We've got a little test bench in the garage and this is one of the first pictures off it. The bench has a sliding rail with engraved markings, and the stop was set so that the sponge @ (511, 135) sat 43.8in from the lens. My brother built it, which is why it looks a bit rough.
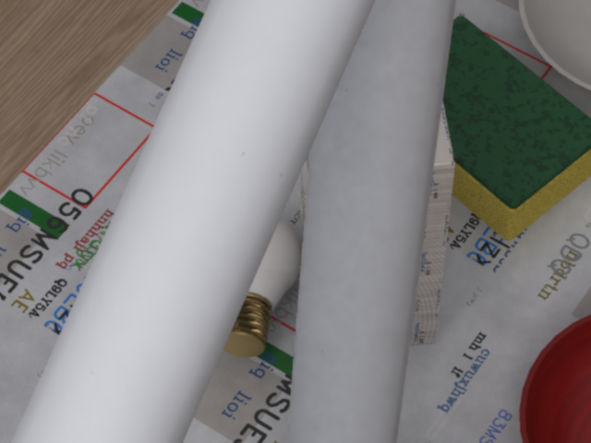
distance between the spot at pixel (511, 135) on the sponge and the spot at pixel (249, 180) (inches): 22
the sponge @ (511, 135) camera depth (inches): 43.8
